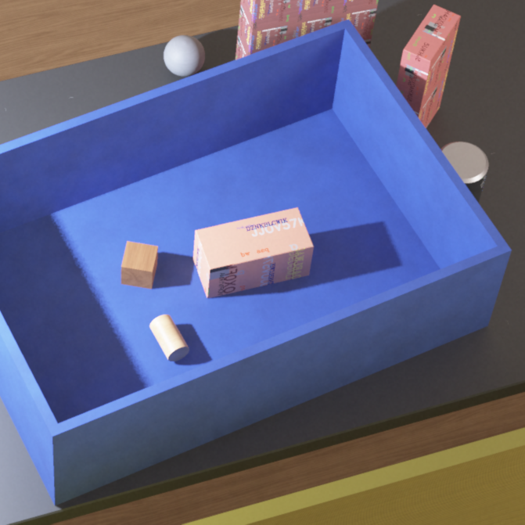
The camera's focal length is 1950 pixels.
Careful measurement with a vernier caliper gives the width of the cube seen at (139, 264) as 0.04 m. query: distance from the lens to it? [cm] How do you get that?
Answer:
True size: about 4.0 cm, as given
Endpoints: (122, 262), (156, 267)
Size in the image = sqrt((156 - 122)^2 + (267 - 262)^2) = 34 px
Distance from the camera = focal length * true size / size in the image = 1950 * 4.0 / 34 = 229.4 cm
